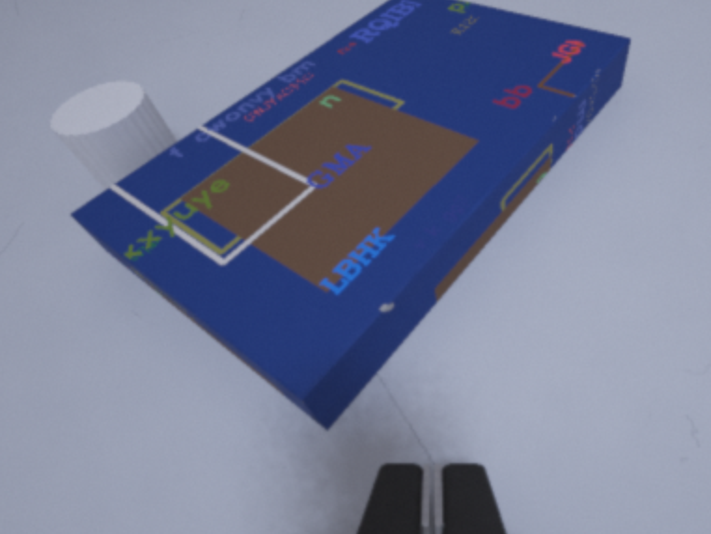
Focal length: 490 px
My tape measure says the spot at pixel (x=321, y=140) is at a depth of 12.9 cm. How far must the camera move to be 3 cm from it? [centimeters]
9.9
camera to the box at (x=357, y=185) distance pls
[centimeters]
11.5
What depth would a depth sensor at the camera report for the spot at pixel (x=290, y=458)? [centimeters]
9.6
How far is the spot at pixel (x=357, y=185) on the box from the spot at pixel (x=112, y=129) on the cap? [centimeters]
7
